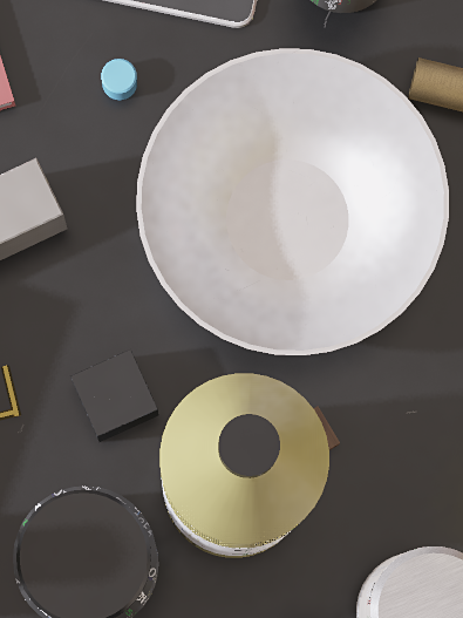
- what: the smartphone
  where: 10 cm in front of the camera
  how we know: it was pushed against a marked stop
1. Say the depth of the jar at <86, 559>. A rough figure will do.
approximately 125 cm
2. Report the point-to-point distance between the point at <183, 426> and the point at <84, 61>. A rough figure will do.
approximately 36 cm
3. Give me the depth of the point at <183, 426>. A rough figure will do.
approximately 114 cm
